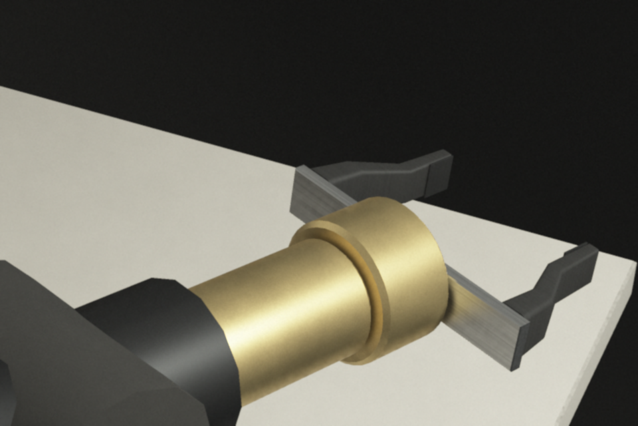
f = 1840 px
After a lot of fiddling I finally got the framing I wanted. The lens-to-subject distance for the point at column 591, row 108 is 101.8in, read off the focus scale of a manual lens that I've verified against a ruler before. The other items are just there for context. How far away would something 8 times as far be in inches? 814.4in
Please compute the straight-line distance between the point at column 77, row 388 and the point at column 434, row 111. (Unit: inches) about 77.9in
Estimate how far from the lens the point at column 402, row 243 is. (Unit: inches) about 28.9in
